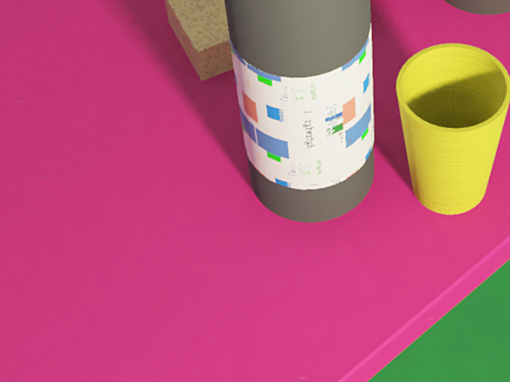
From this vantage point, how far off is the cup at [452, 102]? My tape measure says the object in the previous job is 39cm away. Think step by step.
True size ≈ 6.7 cm
Edges: (401, 114), (498, 141)
Size in the image = √((498 - 401)² + (141 - 114)²) = 101 px
Focal length ≈ 1360 px
Distance from the camera = focal length · true size / size in the image = 1360 · 6.7 / 101 = 90.2 cm
